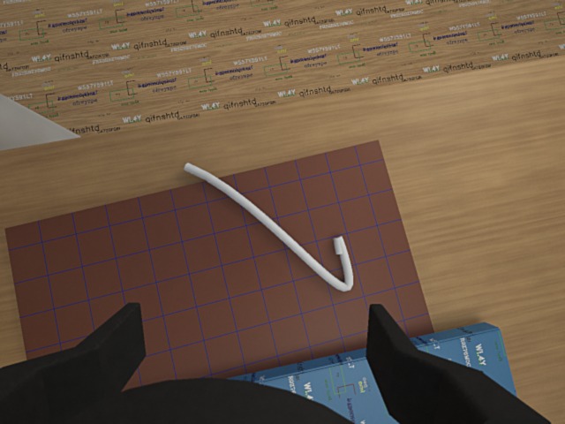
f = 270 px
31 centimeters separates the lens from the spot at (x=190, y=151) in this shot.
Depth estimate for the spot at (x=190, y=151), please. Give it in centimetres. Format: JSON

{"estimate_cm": 31}

